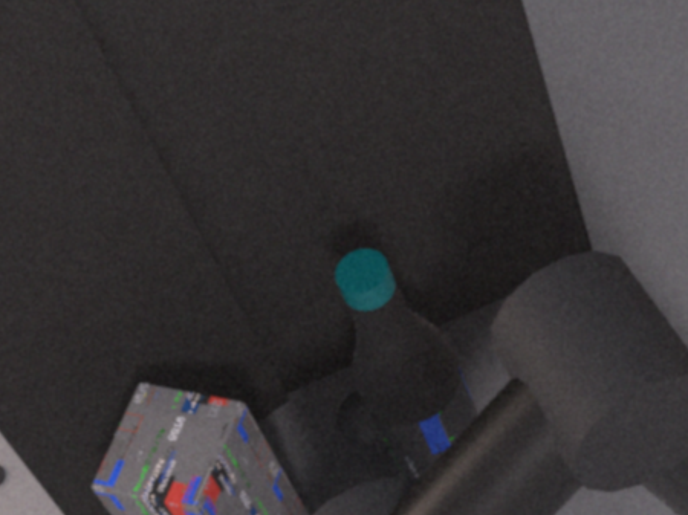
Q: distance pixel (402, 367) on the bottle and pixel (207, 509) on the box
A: About 5.5 inches apart.
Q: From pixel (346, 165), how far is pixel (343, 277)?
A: Approximately 4.8 inches.
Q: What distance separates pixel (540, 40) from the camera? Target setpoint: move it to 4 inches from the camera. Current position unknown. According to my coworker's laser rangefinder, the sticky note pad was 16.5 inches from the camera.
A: The depth is 58.9 inches.
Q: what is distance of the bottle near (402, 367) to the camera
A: It's roughly 45.7 inches from the lens.
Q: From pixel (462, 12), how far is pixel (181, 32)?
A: About 6.6 inches.
